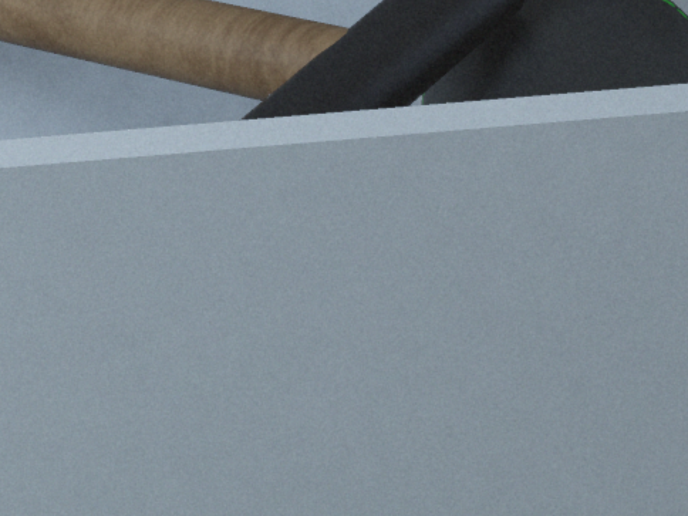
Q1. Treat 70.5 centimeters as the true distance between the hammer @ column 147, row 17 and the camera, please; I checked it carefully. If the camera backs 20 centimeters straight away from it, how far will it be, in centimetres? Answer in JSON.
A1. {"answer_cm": 90.5}

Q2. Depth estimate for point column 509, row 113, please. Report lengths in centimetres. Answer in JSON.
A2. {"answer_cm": 56}

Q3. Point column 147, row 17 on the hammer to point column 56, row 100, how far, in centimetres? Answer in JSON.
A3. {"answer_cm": 17.6}

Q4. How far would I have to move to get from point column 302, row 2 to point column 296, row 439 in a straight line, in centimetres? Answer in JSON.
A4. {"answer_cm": 30.1}

